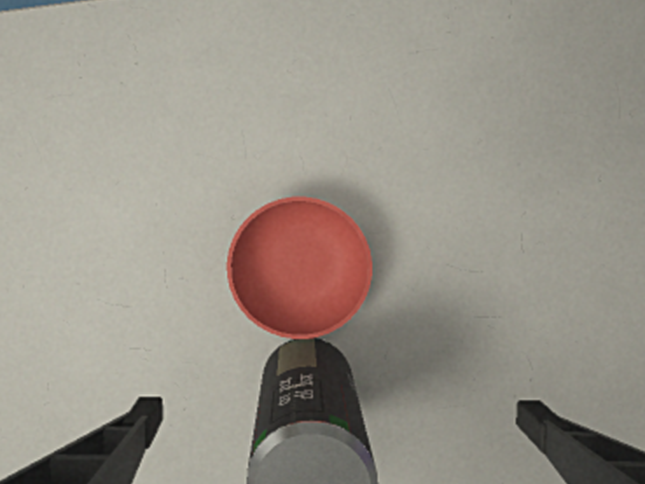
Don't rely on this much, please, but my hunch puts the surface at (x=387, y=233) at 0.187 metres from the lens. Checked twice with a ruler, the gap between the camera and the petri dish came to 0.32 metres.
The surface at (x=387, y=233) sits 0.355 metres from the camera.
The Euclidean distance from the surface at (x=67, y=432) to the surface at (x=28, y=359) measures 0.064 metres.
